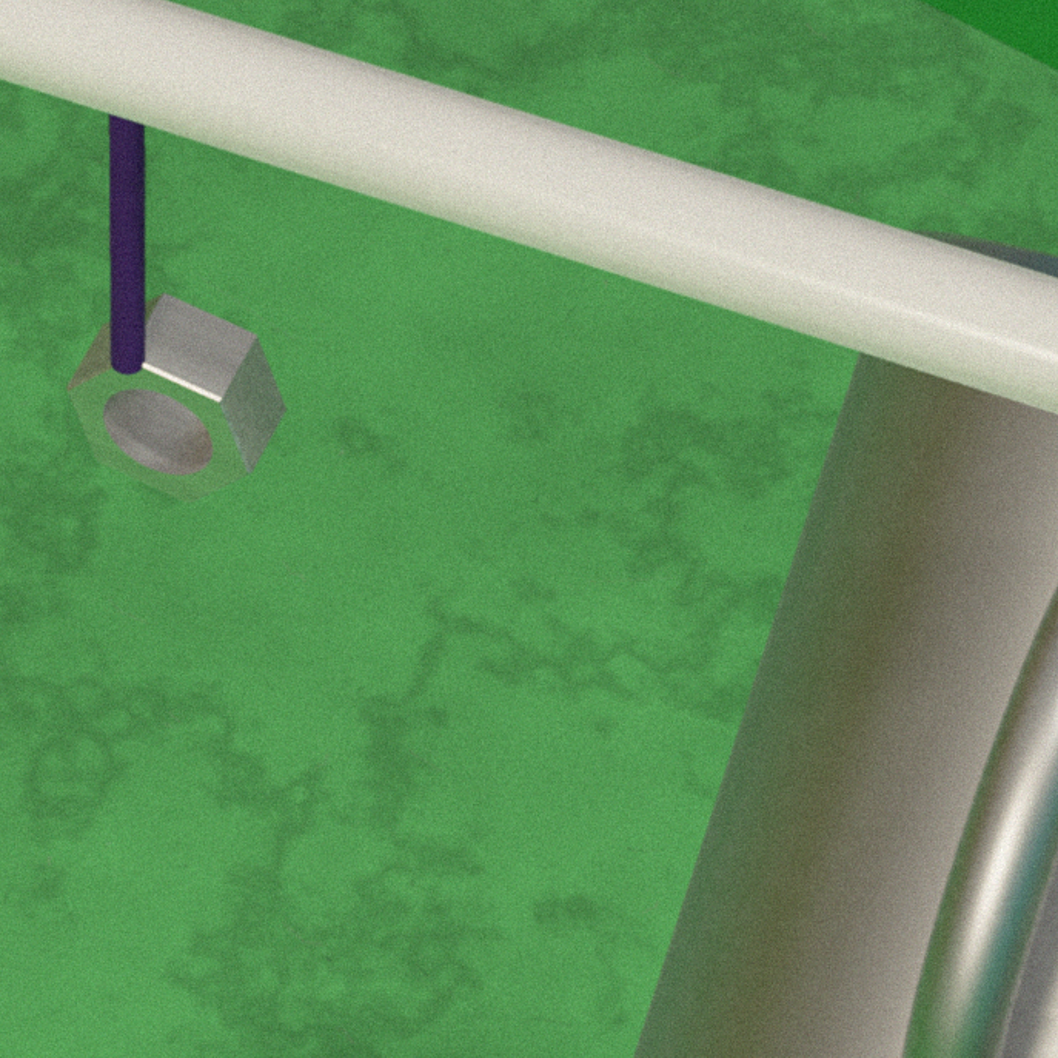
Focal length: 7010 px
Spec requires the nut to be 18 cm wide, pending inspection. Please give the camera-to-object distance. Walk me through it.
True size ≈ 2.2 cm
Opposite edges: (84, 355), (268, 440)
Size in pixels = √((268 − 84)² + (440 − 355)²) = 203 px
Depth = focal length × true size ÷ size in pixels = 7010 × 2.2 ÷ 203 = 76.0 cm
